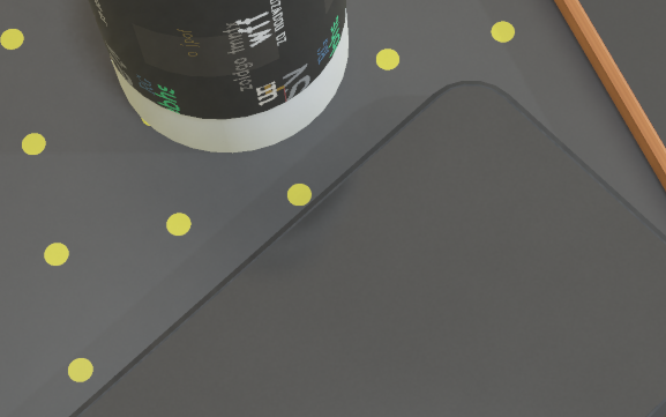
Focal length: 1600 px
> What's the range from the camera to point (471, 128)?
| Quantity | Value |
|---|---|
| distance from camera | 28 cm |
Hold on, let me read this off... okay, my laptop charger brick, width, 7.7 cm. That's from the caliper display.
28 cm
